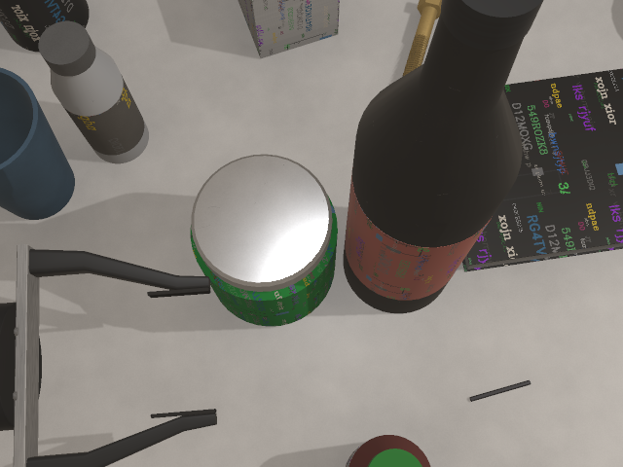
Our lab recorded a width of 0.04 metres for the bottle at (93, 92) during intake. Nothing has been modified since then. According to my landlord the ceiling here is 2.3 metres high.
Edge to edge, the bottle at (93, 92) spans 0.04 metres.
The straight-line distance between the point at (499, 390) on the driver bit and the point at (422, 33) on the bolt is 0.27 metres.
